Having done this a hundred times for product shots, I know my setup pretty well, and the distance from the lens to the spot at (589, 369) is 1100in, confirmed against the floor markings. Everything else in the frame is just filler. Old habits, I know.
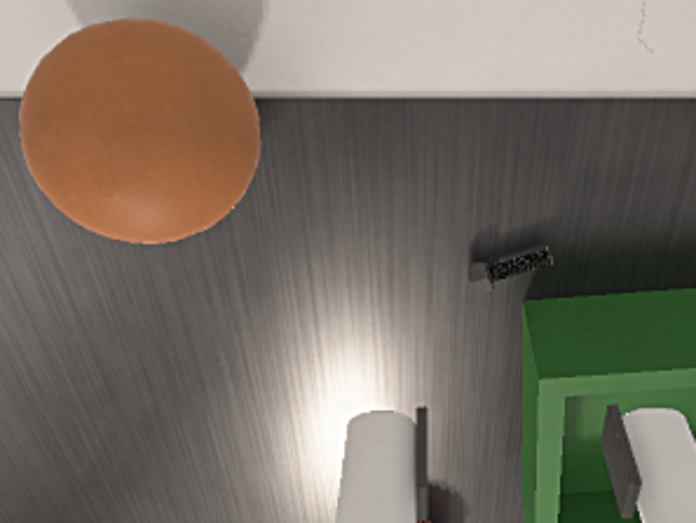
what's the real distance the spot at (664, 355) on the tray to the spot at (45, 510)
8.6in
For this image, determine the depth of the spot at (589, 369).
I think there's been a mix-up: it looks like 6.2in, not 1100in.
